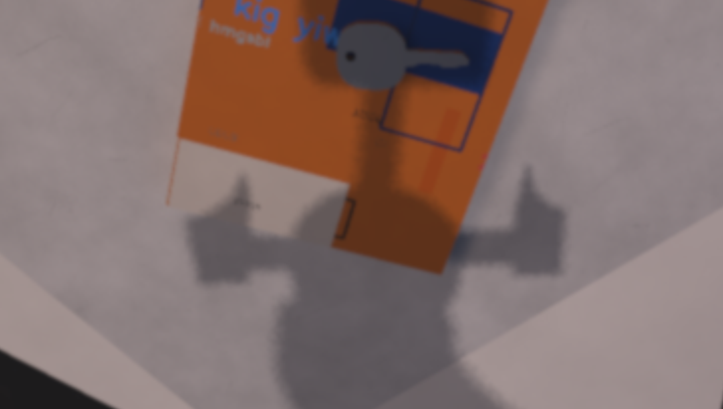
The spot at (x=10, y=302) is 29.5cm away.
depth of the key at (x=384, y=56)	22.6cm.
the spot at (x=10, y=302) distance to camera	29.5cm.
